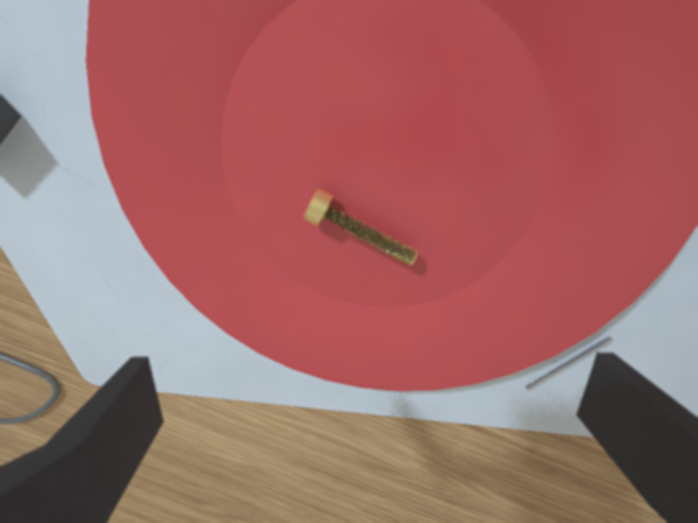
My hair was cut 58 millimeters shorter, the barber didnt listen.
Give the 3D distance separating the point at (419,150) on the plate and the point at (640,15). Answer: about 77 millimeters
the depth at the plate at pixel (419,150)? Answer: about 147 millimeters
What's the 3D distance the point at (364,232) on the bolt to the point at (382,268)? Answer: about 28 millimeters
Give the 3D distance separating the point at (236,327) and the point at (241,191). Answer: about 79 millimeters
